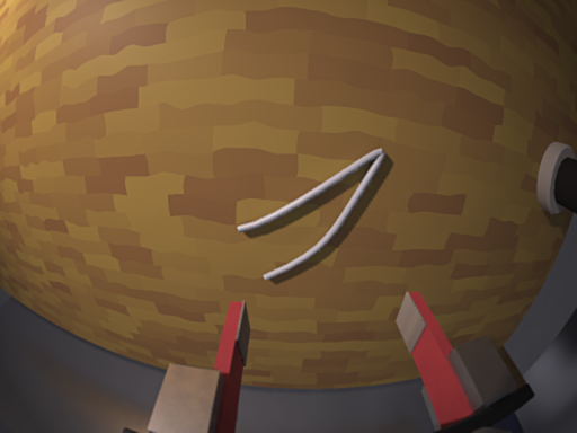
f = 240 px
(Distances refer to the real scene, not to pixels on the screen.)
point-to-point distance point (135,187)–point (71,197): 4.1 in
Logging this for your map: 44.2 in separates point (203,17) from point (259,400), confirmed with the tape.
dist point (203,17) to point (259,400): 44.2 in
